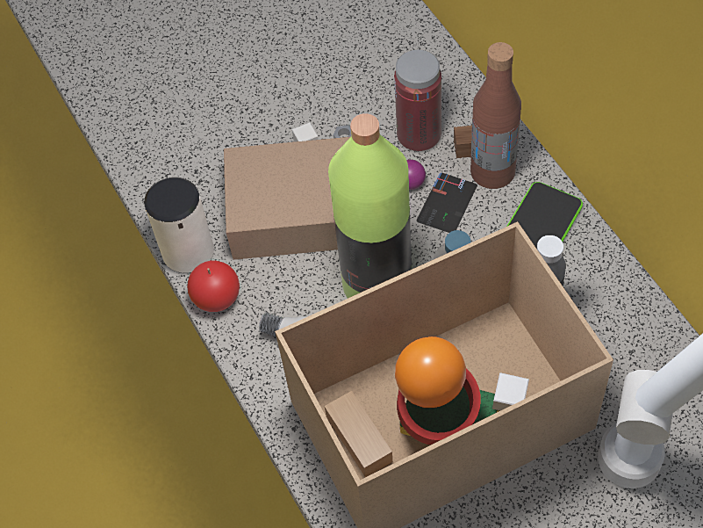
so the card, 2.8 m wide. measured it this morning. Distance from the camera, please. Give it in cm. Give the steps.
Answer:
2.8 m can't be right, so I'll go by the picture.
Real size ≈ 5.2 cm
Opposite edges: (429, 194), (464, 211)
Size in pixels = sqrt((464 - 429)^2 + (211 - 194)^2) = 39 px
Focal length ≈ 1220 px
Depth = focal length * real size / size in pixels = 1220 * 5.2 / 39 = 162.7 cm
